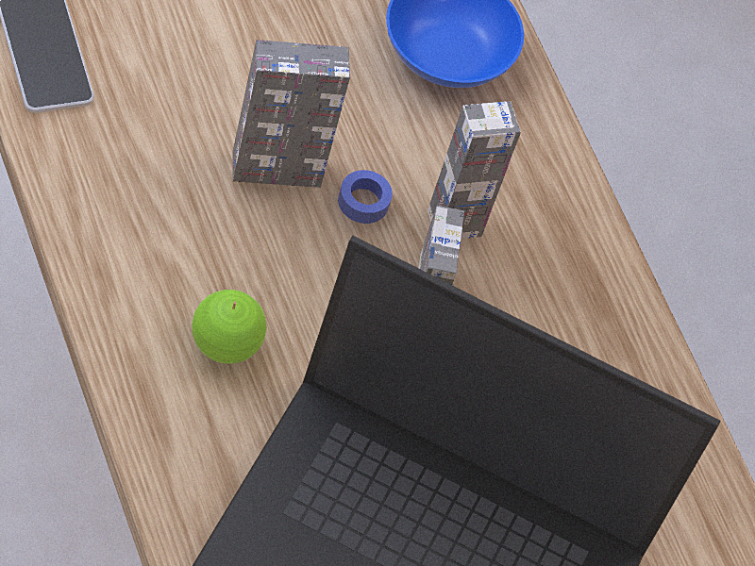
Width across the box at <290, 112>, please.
0.3 feet

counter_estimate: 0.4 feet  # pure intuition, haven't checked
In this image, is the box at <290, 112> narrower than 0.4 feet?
Yes

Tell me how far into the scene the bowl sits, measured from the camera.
8.4 feet

